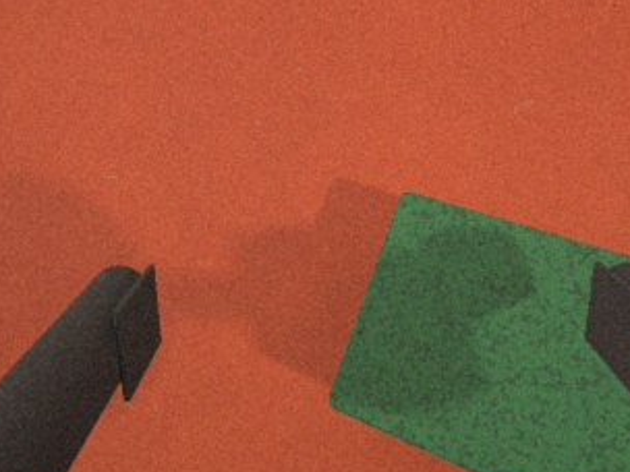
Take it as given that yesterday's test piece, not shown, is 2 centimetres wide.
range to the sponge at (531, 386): 16 centimetres
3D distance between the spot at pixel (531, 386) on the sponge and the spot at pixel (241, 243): 13 centimetres
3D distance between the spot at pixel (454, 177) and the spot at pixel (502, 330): 7 centimetres
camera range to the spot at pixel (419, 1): 24 centimetres
